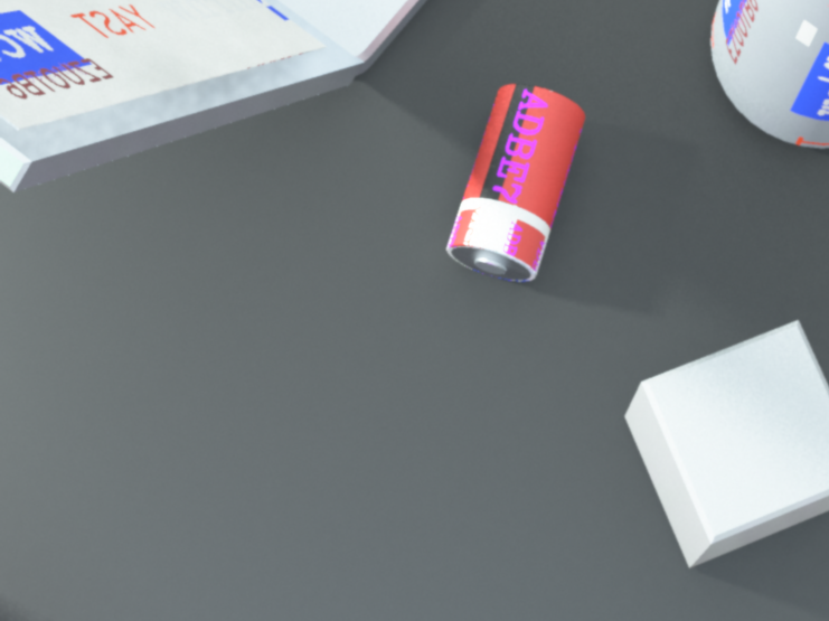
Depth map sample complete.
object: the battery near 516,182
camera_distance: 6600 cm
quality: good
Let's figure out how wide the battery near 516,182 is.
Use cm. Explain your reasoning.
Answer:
6600 cm can't be right, so I'll go by the picture.
Depth ≈ 61.6 cm
Edges: (473, 167), (559, 196)
Apparent size = √((559 - 473)² + (196 - 167)²) = 91 px
Focal length ≈ 2200 px
True size = depth · apparent size / focal length = 61.6 · 91 / 2200 = 2.5 cm
